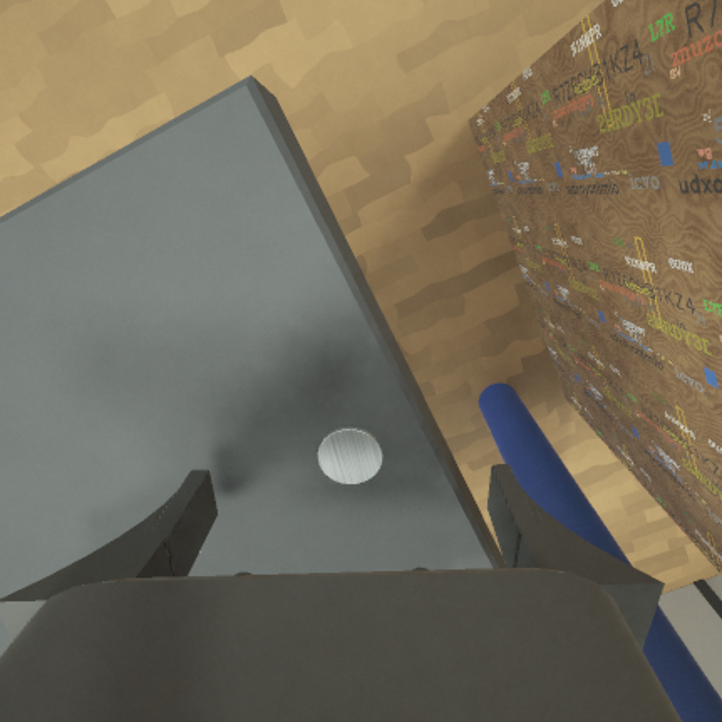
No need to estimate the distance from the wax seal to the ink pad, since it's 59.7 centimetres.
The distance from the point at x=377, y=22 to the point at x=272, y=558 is 83.3 centimetres.
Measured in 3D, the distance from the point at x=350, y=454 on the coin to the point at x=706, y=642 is 140.4 centimetres.
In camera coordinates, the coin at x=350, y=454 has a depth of 13.9 centimetres.
